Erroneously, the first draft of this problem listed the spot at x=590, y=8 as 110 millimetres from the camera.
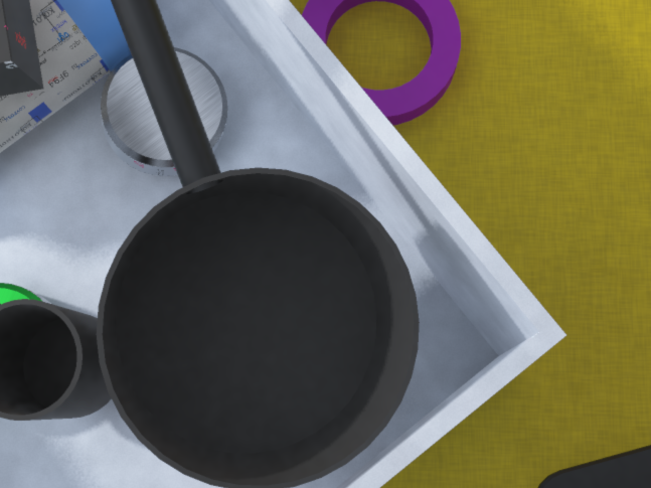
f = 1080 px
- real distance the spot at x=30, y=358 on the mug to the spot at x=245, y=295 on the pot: 154 millimetres
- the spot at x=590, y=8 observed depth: 781 millimetres
